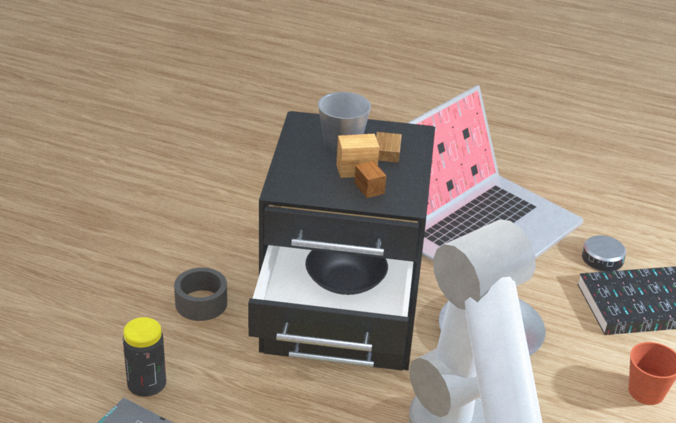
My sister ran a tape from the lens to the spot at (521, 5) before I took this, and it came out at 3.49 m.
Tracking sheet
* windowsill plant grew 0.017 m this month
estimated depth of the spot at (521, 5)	3.49 m
